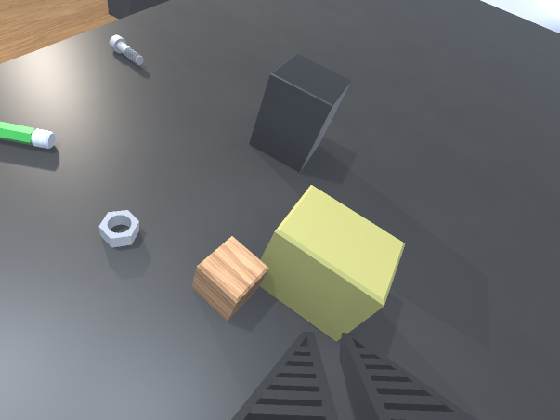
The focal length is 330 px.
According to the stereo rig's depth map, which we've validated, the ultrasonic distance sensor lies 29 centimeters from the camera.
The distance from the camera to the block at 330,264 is 13.4 centimeters.
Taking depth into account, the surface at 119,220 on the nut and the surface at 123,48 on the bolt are 16.9 centimeters apart.
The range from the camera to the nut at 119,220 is 16.4 centimeters.
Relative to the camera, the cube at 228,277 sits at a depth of 14.2 centimeters.
